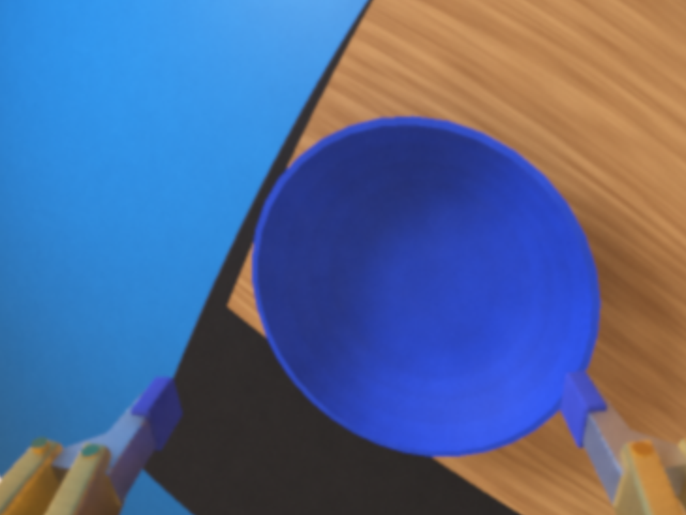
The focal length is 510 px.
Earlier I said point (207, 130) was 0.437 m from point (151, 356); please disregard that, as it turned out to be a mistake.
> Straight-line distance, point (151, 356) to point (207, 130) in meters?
0.888
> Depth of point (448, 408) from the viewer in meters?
0.215
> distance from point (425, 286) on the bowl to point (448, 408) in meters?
0.056
